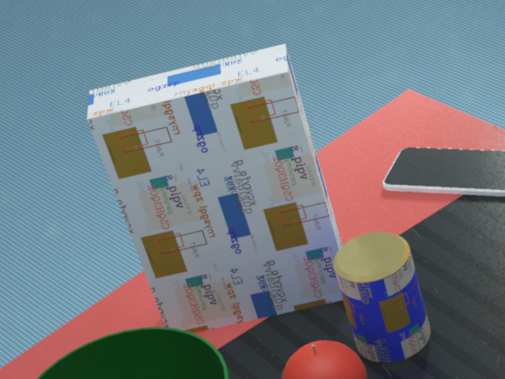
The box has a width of 0.2 m.
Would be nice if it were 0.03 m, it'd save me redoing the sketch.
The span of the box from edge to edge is 0.2 m.
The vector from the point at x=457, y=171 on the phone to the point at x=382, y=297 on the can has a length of 0.31 m.
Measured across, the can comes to 0.07 m.
